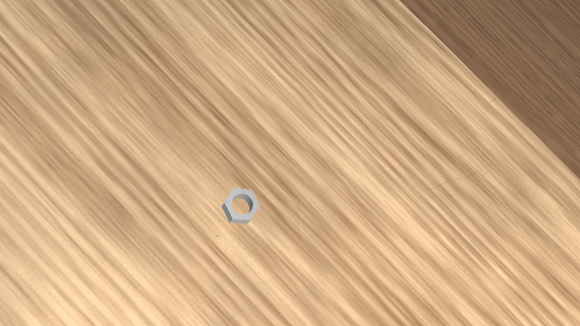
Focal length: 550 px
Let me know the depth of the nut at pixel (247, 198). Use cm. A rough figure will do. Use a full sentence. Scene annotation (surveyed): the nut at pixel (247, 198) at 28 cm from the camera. The depth at the nut at pixel (247, 198) is 28 cm.
